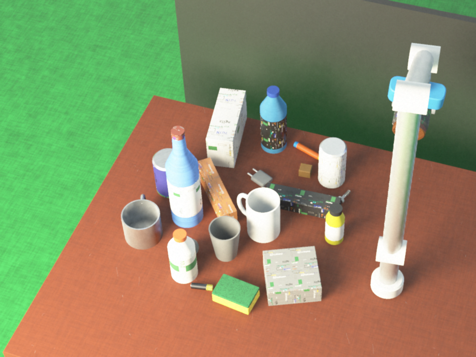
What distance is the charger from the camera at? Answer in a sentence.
The range from the camera to the charger is 2.5 m.
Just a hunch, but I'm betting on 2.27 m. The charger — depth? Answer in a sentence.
The charger has a depth from the camera of 2.5 m.
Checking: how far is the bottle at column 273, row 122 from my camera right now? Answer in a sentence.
Relative to the camera, the bottle at column 273, row 122 sits at a depth of 2.49 m.
